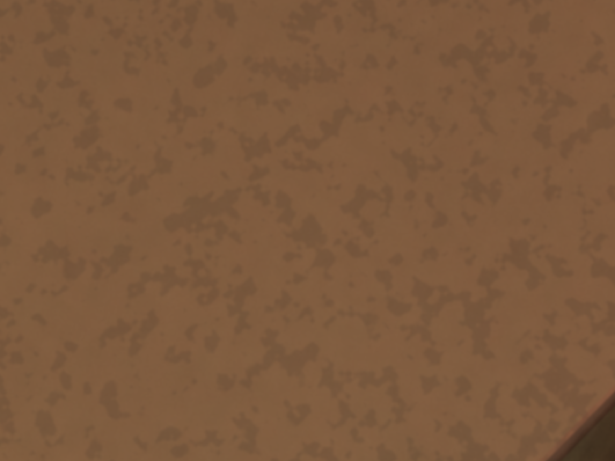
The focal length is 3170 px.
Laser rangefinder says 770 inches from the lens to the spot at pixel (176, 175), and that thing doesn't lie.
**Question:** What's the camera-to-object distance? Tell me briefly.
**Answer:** I think there's been a mix-up: it looks like 22.3 inches, not 770 inches.

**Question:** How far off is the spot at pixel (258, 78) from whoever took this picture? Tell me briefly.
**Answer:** Somewhere near 22.5 inches.

